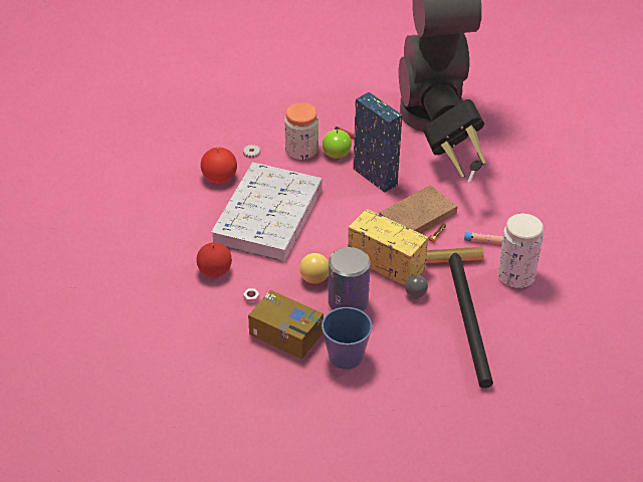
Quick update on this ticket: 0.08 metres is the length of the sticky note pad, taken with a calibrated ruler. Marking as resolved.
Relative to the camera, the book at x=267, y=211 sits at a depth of 2.29 metres.
